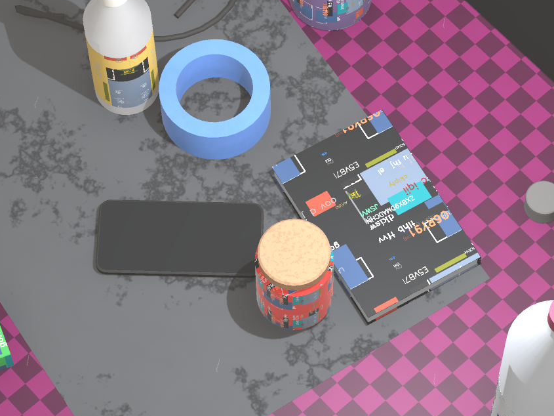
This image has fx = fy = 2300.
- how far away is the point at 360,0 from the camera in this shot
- 2.31 m
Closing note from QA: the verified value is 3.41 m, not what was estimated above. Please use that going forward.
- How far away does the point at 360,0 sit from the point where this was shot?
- 3.41 m
